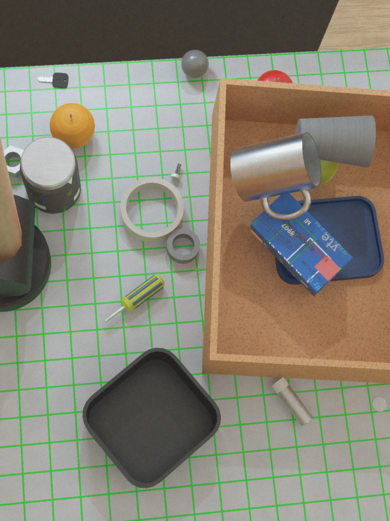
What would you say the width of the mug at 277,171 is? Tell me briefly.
Roughly 121 mm.

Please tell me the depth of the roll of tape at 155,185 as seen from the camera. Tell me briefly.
Looks like 1300 mm.

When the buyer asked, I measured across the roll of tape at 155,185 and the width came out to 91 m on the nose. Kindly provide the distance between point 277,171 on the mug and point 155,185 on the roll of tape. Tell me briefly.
That's roughly 220 mm.

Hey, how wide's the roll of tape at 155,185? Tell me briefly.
I think there's been a mix-up: it looks like 91 mm, not 91 m.

